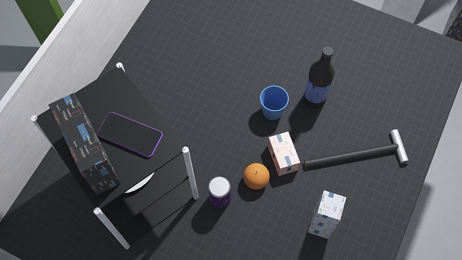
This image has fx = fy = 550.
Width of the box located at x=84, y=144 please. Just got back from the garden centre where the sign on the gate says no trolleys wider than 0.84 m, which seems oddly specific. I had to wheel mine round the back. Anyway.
0.06 m

